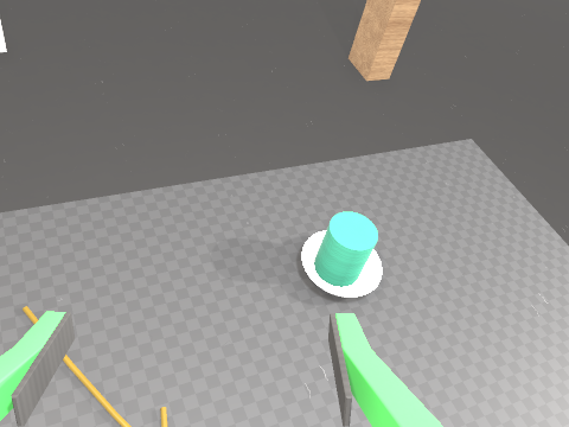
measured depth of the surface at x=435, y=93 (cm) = 216
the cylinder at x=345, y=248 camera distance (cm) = 46
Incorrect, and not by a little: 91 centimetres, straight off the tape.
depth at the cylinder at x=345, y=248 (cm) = 91
